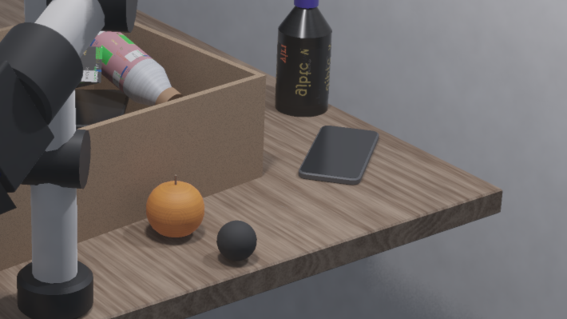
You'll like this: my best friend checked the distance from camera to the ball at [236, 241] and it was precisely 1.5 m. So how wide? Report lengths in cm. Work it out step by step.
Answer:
Depth = 150.0 cm, as given
Opposite edges: (216, 241), (256, 241)
Apparent span = 256 - 216 = 40 px
Focal length ~ 1580 px
True span = depth * apparent span / focal length = 150.0 * 40 / 1580 = 3.8 cm
